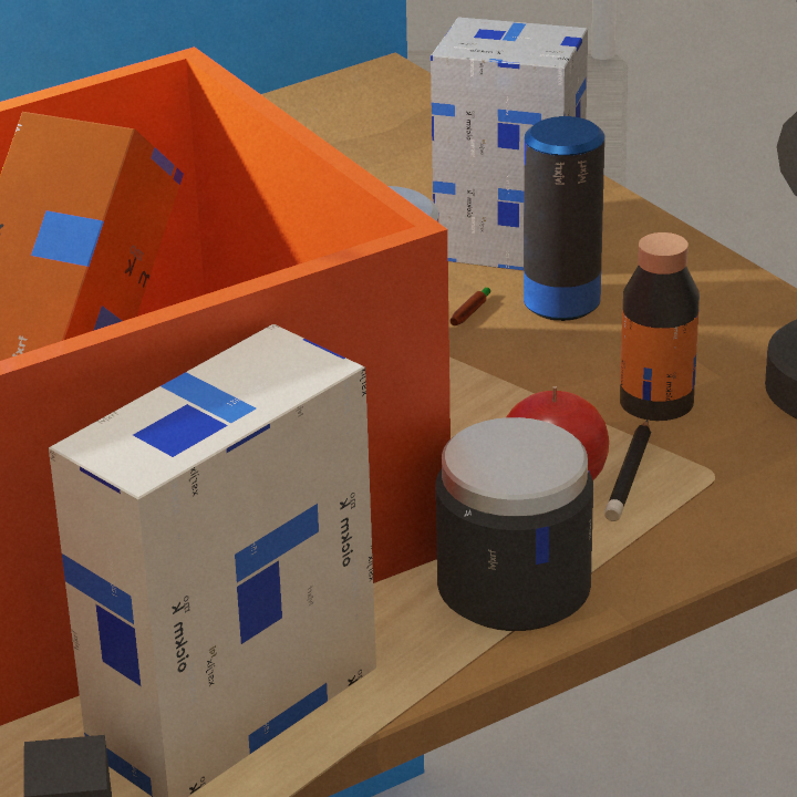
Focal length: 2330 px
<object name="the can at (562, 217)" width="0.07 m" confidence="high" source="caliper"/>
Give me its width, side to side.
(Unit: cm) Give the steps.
Real span = 7.0 cm (as stated)
No estimate is needed, so the answer is 7.0 cm.
